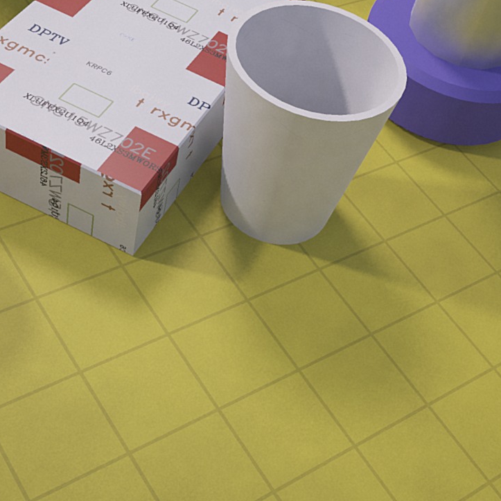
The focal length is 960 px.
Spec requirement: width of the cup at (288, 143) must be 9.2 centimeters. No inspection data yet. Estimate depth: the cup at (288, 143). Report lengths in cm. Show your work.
Physical size ~ 6.0 cm
Edges: (223, 119), (383, 126)
Apparent size = sqrt((383 - 223)**2 + (126 - 119)**2) = 160 px
Depth = focal length * physical size / apparent size = 960 * 6.0 / 160 = 36.0 cm
